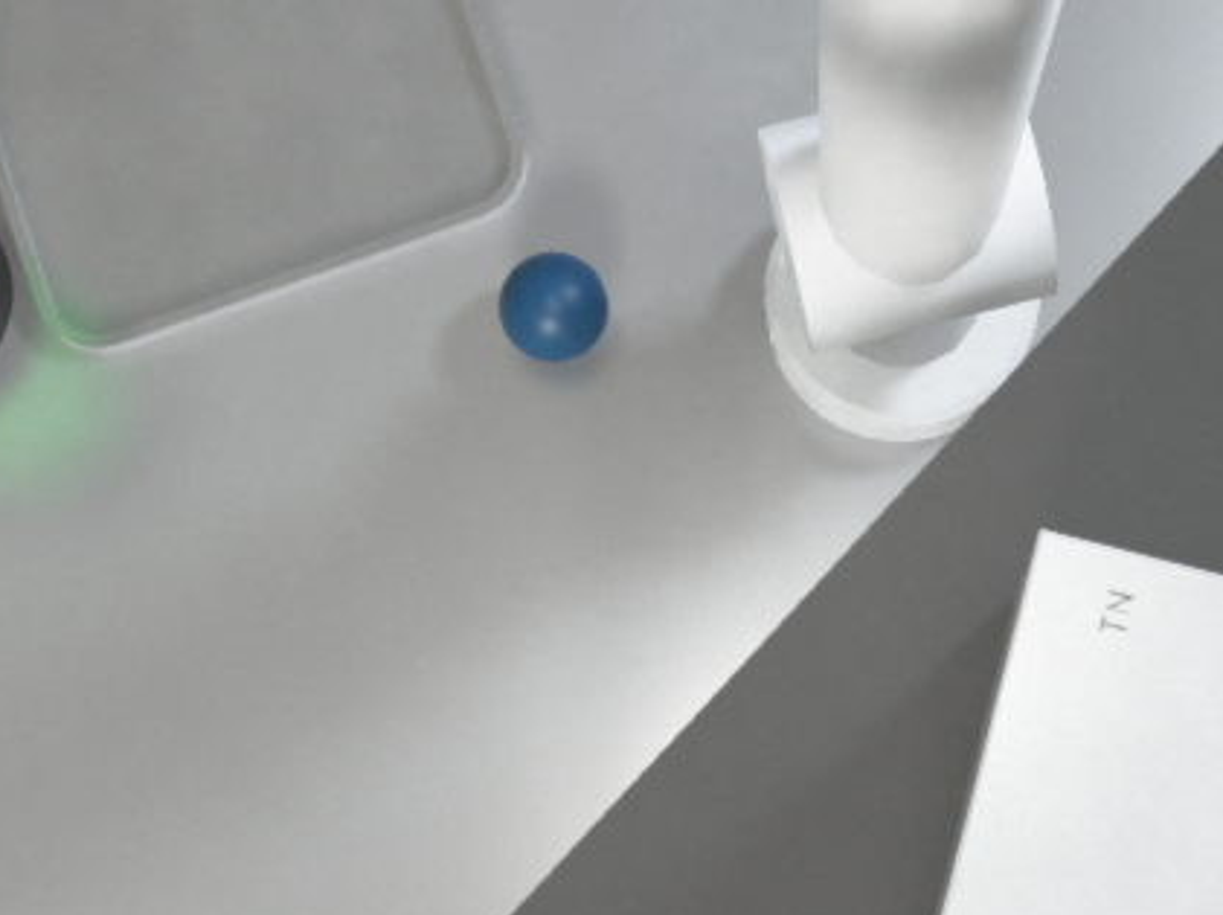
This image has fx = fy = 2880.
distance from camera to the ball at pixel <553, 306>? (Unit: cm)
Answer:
109.8 centimeters
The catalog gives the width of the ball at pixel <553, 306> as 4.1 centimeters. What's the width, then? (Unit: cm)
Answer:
4.1 centimeters
